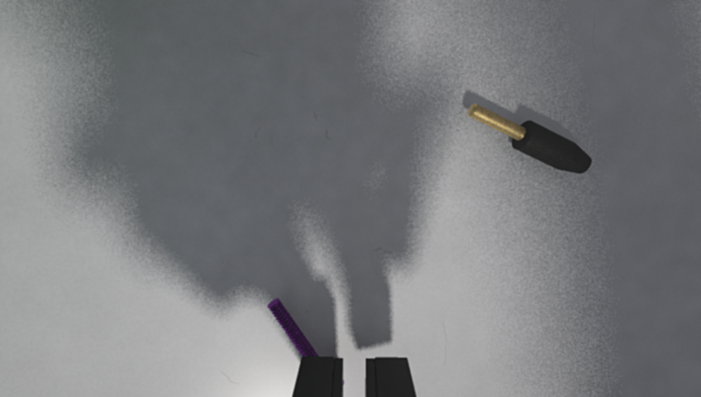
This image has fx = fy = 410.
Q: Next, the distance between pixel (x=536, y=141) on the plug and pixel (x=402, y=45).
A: 46 millimetres.
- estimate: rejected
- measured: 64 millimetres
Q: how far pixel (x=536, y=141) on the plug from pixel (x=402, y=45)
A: 64 millimetres.
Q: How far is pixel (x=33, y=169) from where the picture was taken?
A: 137 millimetres.
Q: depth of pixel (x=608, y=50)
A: 174 millimetres.
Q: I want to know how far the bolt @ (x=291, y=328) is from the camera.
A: 153 millimetres.
